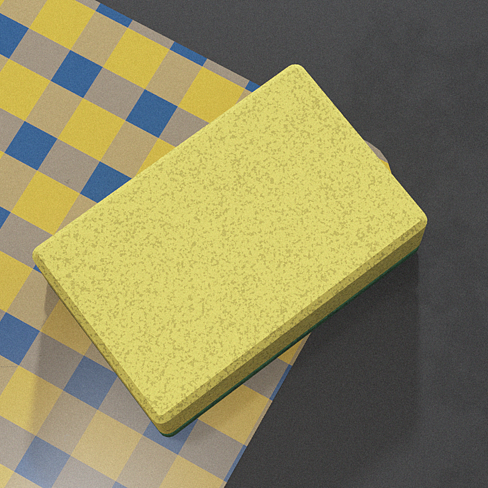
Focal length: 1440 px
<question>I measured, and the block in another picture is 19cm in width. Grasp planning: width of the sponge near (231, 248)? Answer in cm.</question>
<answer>7</answer>
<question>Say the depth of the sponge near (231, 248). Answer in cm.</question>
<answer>41</answer>
